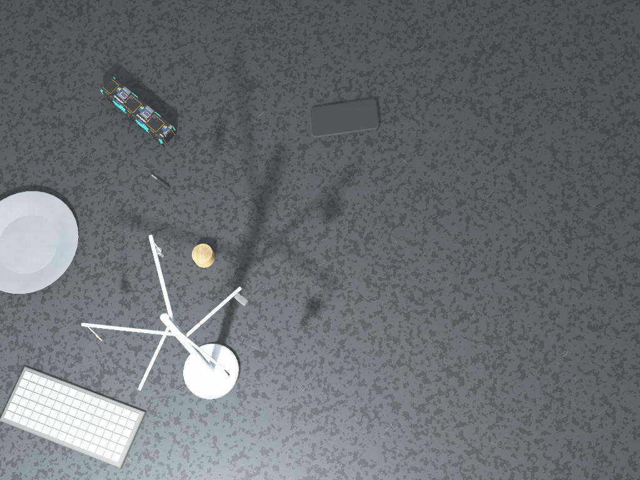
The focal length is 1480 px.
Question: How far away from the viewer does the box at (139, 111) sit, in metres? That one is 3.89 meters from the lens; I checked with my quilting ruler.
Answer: 3.89 meters

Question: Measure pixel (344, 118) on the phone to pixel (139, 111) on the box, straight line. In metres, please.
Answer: 0.54 meters

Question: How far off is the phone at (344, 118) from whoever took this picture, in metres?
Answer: 3.82 meters

